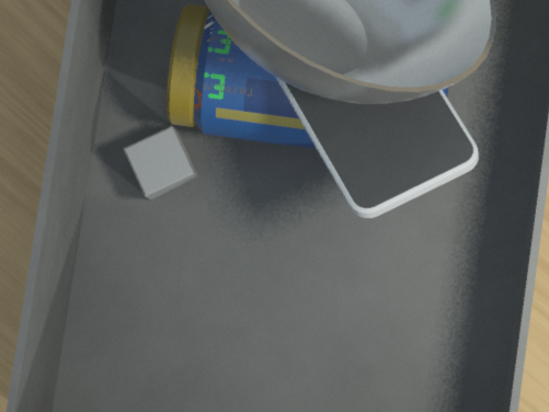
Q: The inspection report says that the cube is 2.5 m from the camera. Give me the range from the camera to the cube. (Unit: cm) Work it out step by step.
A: Distance from the camera = 250.0 cm (as stated)
So the depth is 250.0 cm.
